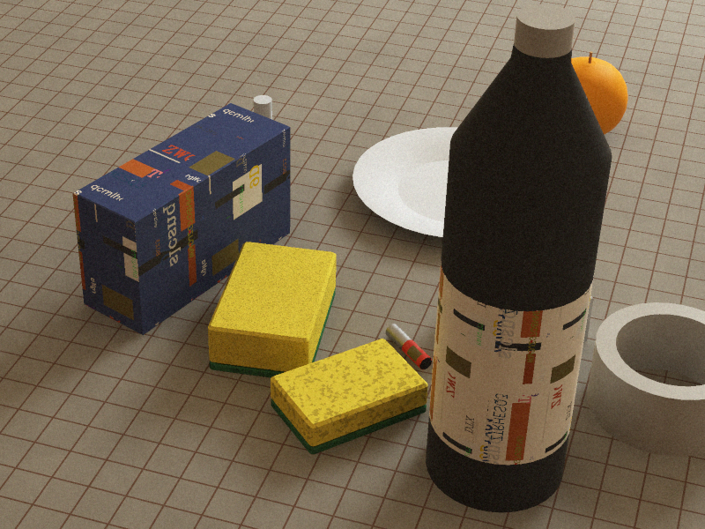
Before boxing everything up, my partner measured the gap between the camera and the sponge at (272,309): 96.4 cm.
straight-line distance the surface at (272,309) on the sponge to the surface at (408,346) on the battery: 9.9 cm
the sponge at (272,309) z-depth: 96.4 cm
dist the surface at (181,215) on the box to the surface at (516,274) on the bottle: 30.6 cm
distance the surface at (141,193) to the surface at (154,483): 20.9 cm
